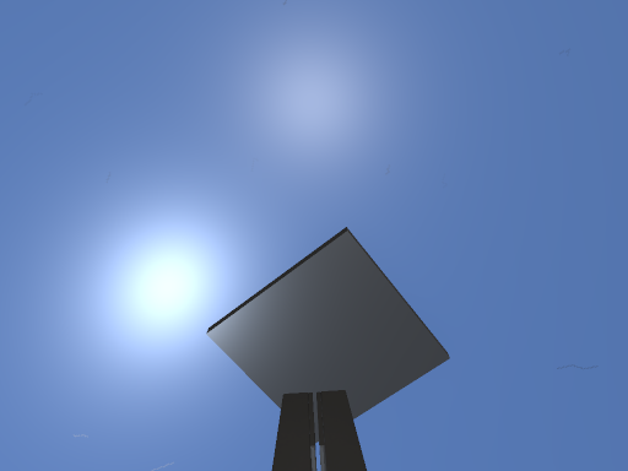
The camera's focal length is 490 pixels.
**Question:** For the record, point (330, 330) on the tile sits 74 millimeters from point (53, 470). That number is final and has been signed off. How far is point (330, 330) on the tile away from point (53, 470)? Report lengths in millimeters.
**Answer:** 74 millimeters

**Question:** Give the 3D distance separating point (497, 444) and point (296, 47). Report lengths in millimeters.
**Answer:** 96 millimeters

